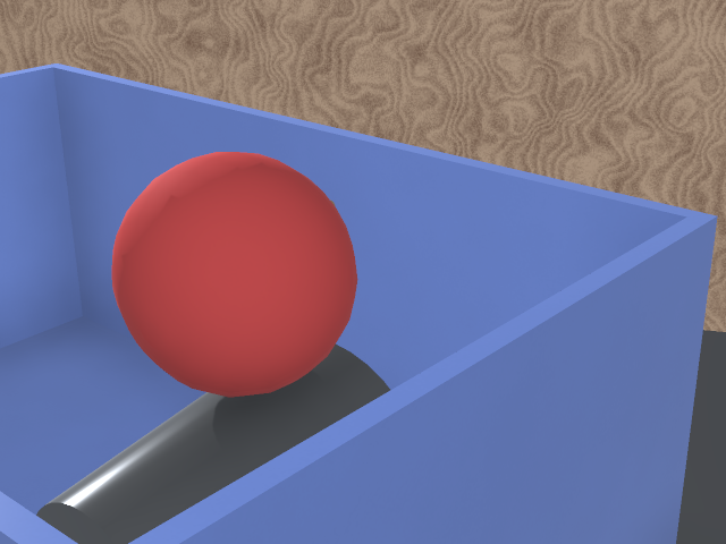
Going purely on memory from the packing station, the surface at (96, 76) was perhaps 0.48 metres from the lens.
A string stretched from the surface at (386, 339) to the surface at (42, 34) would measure 0.574 metres.
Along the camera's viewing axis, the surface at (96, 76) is 0.447 metres out.
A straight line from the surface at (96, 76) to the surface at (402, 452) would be 0.294 metres long.
